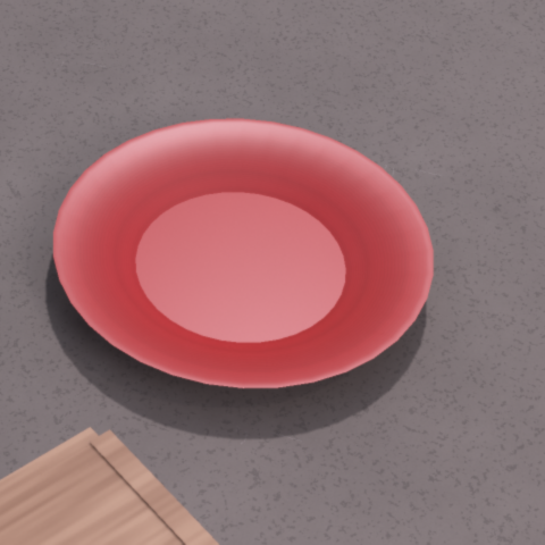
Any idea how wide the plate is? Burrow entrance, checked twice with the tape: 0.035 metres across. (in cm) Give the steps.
Depth ≈ 62.2 cm
Endpoints: (53, 253), (433, 253)
Size in the image = 433 − 53 = 380 px
Focal length ≈ 1550 px
True size = depth × size in the image ÷ focal length = 62.2 × 380 ÷ 1550 = 15.2 cm
